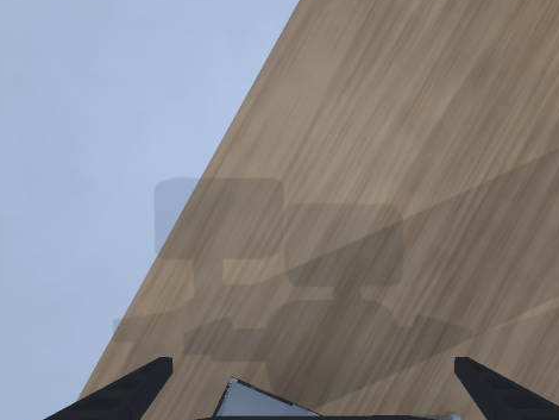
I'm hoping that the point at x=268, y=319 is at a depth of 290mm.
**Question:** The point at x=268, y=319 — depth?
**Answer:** about 191mm

